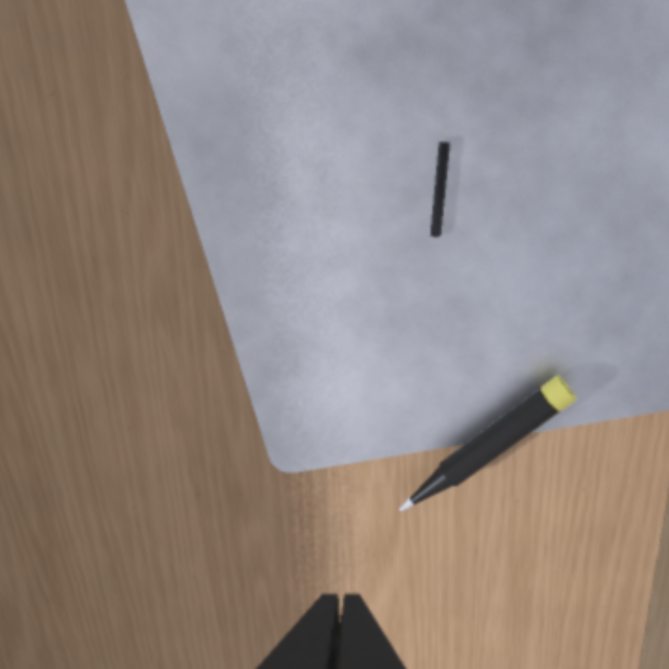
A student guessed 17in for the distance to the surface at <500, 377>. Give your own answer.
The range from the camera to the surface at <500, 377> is 15in.
